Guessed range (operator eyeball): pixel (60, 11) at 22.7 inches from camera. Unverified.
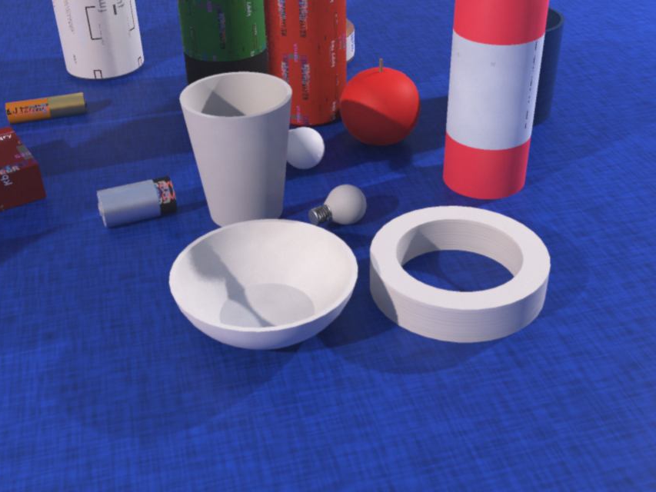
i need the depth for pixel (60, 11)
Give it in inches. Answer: 29.3
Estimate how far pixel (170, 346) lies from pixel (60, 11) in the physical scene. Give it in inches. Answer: 16.4
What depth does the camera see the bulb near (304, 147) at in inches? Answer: 24
